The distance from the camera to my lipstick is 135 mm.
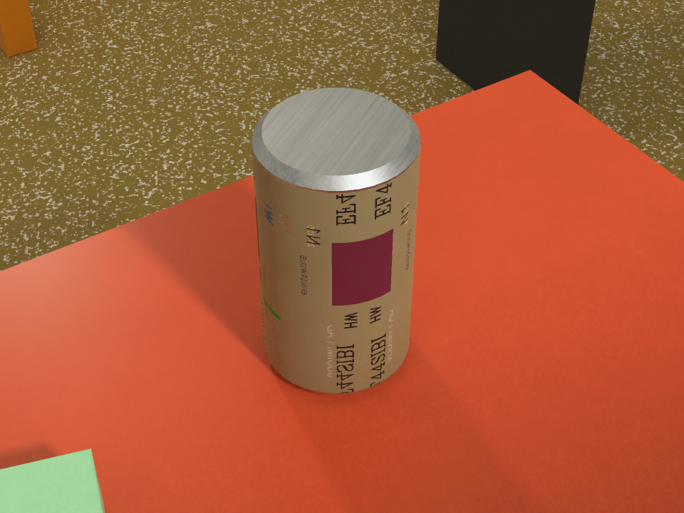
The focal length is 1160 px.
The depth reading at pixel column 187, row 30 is 2236 mm.
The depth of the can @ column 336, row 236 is 446 mm.
